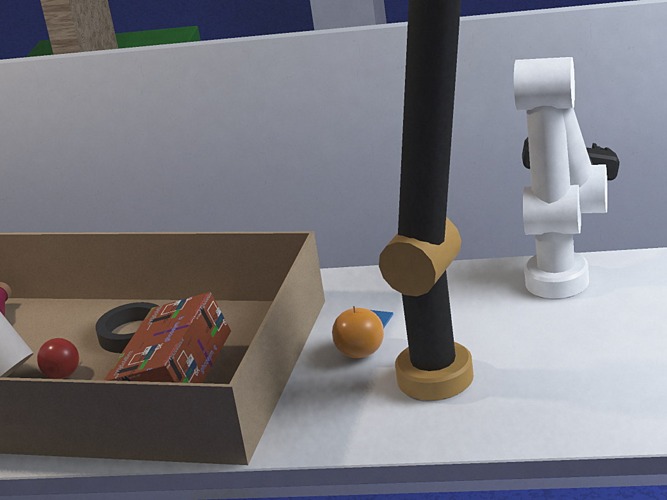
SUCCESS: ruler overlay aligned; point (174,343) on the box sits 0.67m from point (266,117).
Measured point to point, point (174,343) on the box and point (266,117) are 0.67m apart.
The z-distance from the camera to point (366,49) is 2.32m.
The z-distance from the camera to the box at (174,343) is 1.85m.
